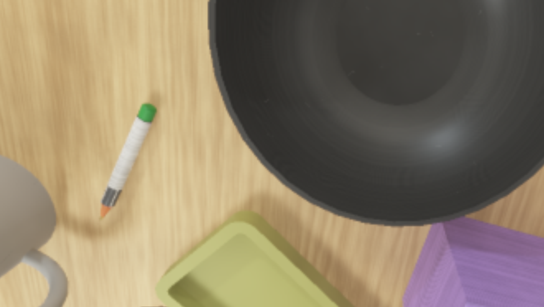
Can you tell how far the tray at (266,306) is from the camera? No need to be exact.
31 cm

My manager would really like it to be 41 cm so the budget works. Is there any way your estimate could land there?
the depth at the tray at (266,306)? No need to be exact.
31 cm

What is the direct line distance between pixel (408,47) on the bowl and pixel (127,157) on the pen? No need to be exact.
17 cm

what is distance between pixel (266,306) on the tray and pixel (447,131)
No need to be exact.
17 cm

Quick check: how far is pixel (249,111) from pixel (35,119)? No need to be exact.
15 cm

